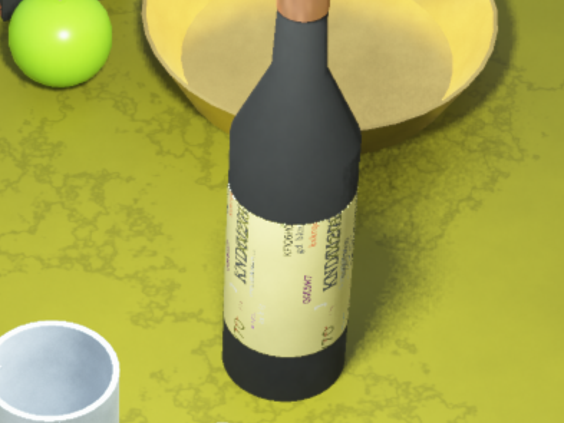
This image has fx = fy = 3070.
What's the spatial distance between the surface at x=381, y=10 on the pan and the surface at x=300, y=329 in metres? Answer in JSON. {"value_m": 0.38}
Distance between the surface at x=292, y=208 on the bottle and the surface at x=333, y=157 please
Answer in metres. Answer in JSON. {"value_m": 0.04}
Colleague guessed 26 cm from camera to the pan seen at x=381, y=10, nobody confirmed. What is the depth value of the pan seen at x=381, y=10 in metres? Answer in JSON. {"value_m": 2.13}
